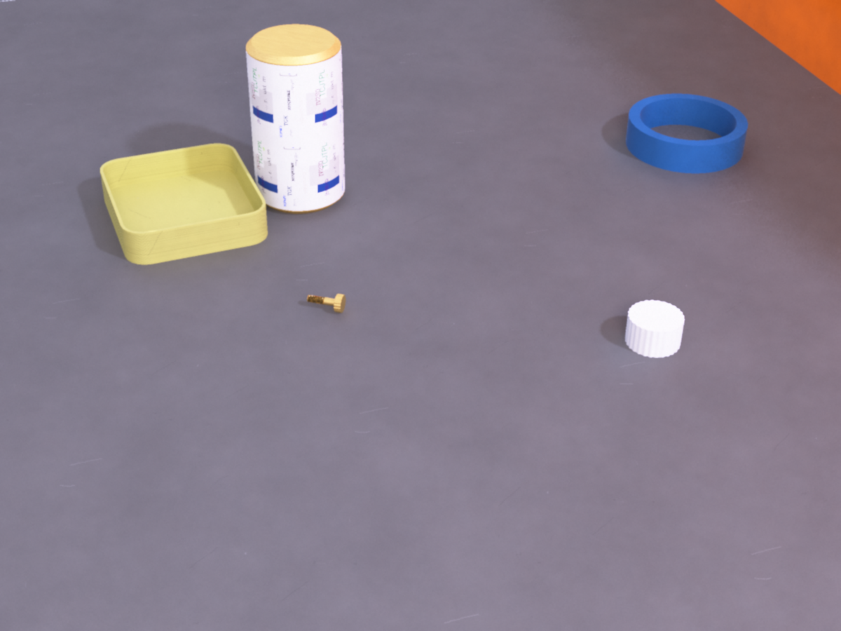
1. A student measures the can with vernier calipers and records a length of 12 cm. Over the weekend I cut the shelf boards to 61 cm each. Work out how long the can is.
12 cm
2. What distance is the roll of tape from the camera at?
87 cm
